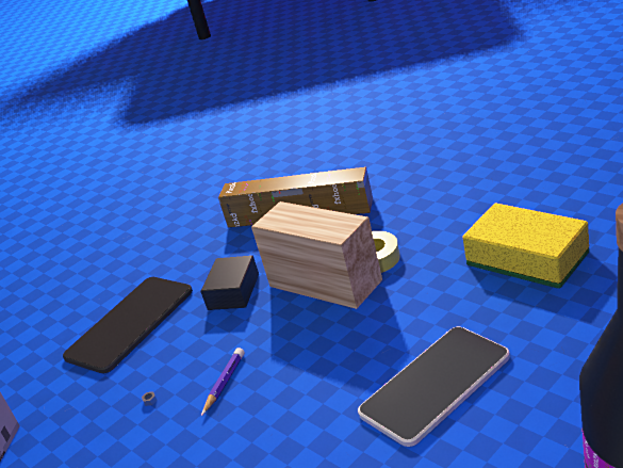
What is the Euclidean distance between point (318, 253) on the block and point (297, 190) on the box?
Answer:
About 191 mm.
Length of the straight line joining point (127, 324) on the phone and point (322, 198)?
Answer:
I'd say 287 mm.
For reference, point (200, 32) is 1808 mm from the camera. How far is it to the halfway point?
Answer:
It works out to 904 mm.
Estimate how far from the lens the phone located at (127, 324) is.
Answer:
949 mm from the camera.
